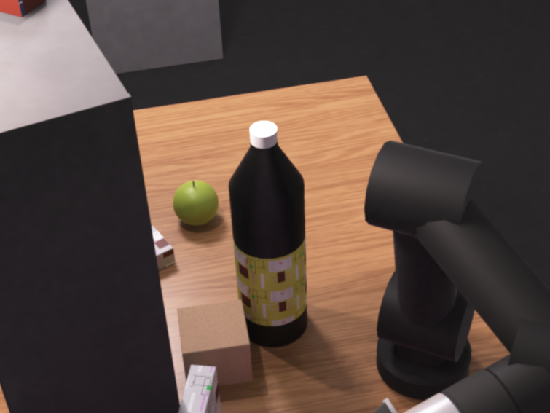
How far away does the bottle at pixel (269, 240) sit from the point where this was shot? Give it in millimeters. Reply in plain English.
The bottle at pixel (269, 240) sits about 1118 mm away.
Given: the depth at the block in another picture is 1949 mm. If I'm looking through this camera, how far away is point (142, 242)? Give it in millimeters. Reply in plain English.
Its depth is about 945 mm.
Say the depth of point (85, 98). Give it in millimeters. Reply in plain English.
I'd estimate 842 mm.
